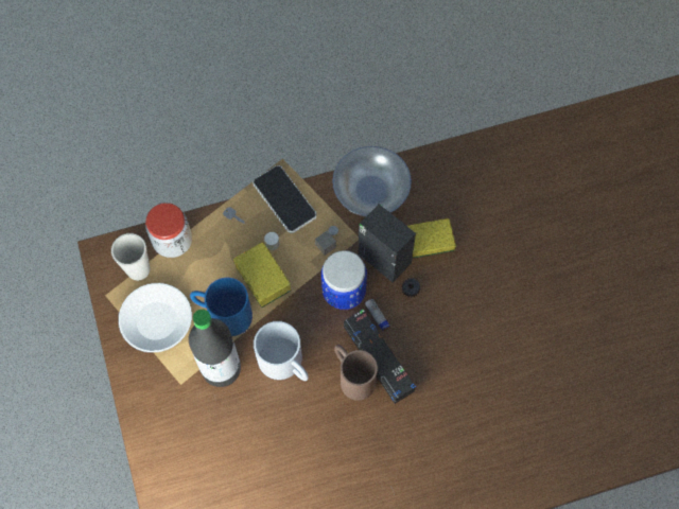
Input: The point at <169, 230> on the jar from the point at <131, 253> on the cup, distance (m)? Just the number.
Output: 0.11
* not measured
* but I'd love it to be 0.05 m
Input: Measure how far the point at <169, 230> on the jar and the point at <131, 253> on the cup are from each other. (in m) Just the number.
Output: 0.11
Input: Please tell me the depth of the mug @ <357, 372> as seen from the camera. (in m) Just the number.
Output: 2.06
